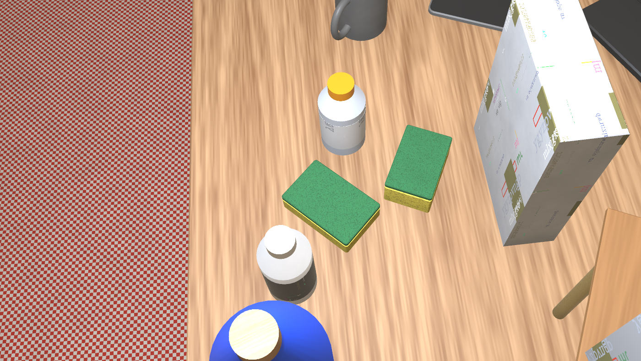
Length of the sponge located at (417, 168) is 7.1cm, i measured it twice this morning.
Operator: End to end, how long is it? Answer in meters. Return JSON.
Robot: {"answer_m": 0.071}
